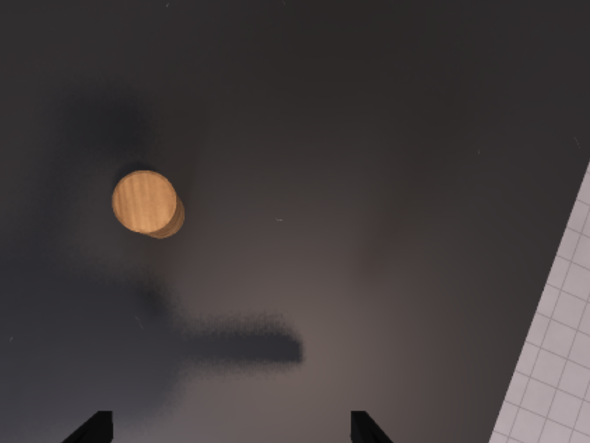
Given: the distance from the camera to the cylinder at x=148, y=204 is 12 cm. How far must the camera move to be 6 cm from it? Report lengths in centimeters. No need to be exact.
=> 6 cm
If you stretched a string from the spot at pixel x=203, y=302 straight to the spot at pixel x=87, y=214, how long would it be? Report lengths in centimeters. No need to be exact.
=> 5 cm
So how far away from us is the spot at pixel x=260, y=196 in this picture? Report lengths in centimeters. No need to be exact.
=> 16 cm
